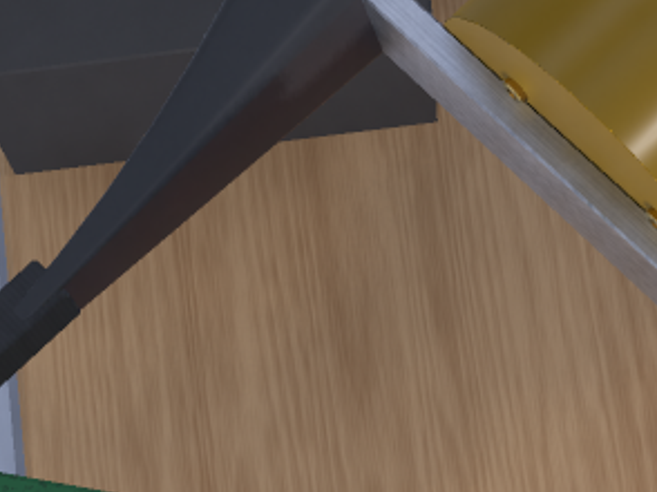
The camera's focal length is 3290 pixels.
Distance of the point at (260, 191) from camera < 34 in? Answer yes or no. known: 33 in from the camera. yes
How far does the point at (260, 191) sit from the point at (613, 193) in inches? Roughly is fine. 14 in
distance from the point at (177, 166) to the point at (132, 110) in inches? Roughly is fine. 11 in
